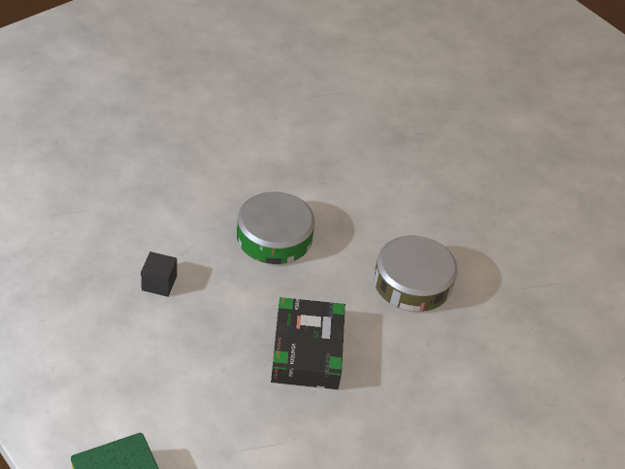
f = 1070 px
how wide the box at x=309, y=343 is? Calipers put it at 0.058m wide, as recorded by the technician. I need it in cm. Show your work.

Real span ≈ 5.8 cm, as given
So the width is 5.8 cm.
